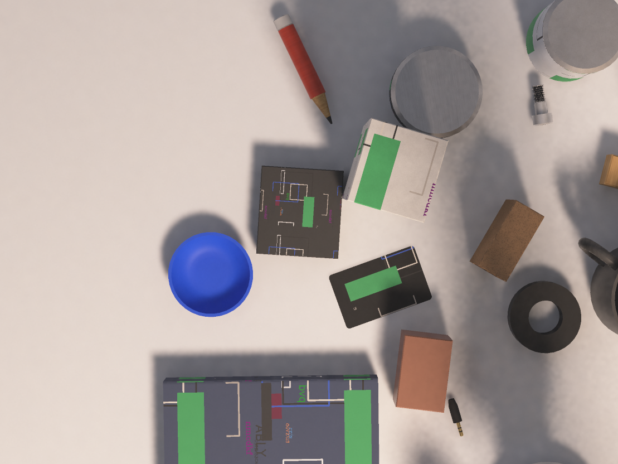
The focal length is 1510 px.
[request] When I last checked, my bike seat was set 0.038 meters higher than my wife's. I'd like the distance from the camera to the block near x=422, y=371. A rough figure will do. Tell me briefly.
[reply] Somewhere near 1.4 meters.
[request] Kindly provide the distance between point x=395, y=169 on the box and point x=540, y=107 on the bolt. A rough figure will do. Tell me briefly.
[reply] Somewhere around 0.2 meters.
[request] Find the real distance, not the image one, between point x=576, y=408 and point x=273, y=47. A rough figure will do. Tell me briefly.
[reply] I'd say 0.4 meters.
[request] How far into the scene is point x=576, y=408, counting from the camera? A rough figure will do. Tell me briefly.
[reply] 1.4 meters, roughly.
